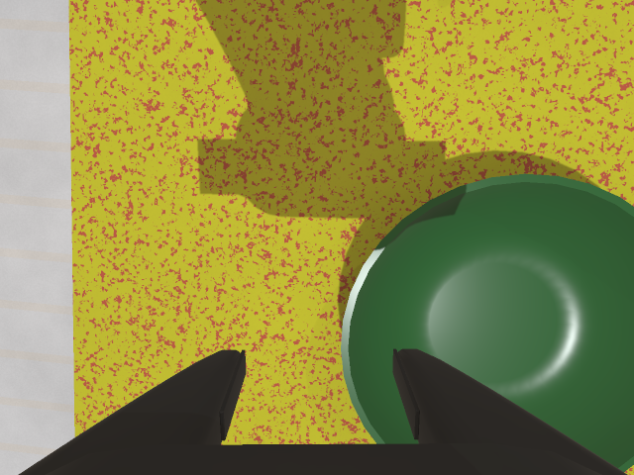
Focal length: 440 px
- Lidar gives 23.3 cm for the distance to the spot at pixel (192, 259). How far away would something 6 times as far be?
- 139.8 cm
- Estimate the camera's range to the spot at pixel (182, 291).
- 23.6 cm
